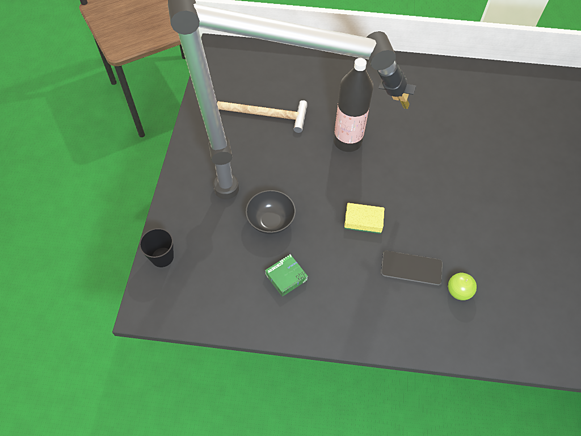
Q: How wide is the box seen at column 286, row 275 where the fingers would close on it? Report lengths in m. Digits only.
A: 0.08
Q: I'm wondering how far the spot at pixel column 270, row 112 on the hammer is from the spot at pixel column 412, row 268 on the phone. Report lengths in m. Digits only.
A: 0.65
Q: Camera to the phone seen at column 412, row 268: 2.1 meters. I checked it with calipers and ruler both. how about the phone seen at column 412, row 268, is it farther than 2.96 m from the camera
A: No.
